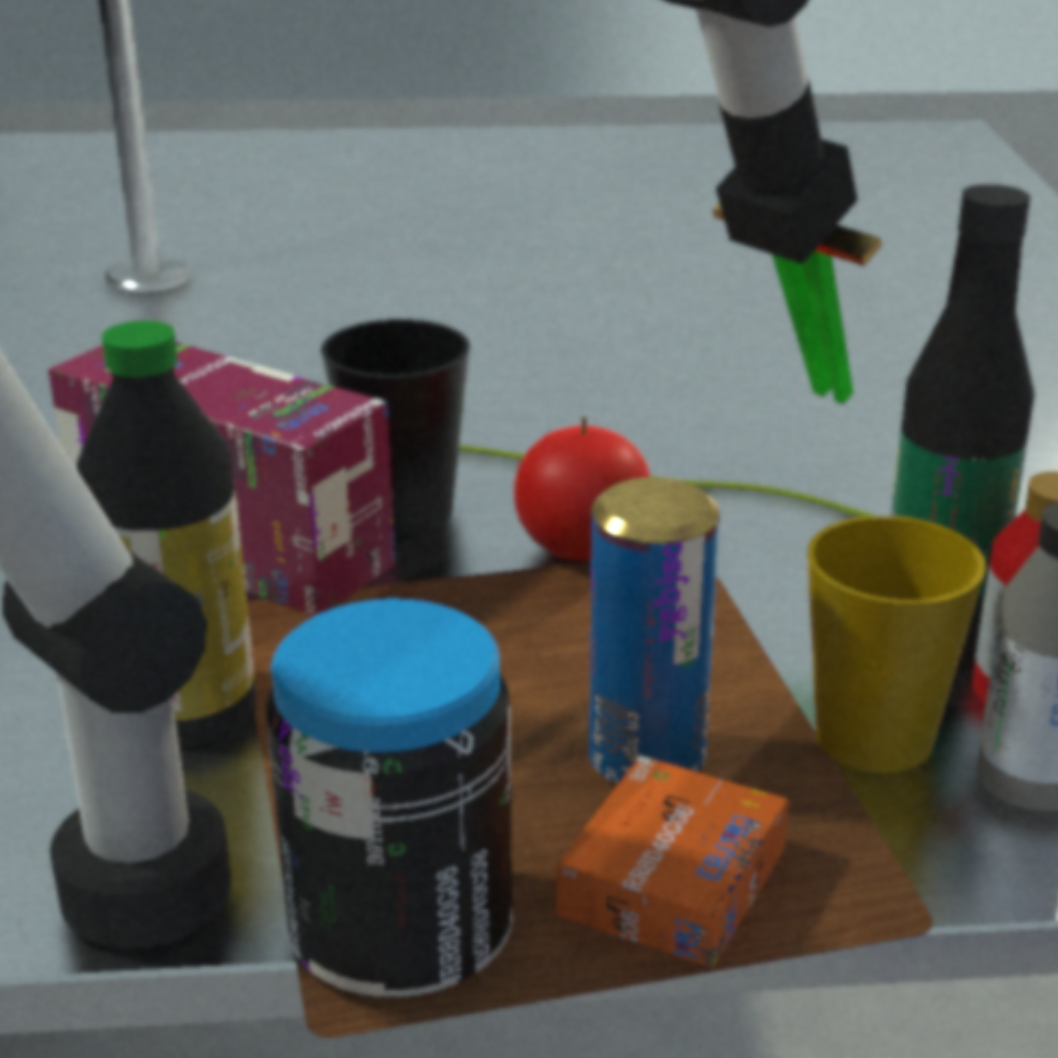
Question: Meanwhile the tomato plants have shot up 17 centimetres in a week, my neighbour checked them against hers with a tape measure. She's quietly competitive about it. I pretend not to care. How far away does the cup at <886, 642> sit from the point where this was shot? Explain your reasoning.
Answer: Real size ≈ 6.4 cm
Opposite edges: (812, 643), (963, 643)
Size in the image = 963 − 812 = 151 px
Focal length ≈ 1750 px
Distance = focal length × real size / size in the image = 1750 × 6.4 / 151 = 74.2 cm
